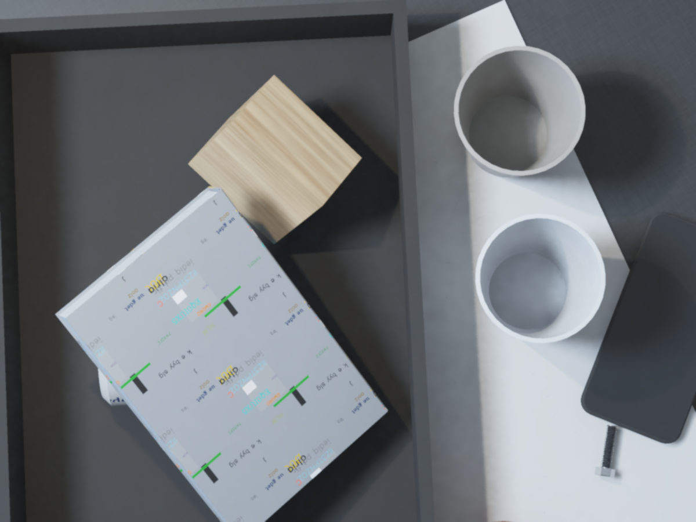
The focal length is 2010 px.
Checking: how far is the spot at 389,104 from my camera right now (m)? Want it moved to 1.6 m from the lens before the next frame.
1.5

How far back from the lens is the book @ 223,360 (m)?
1.4

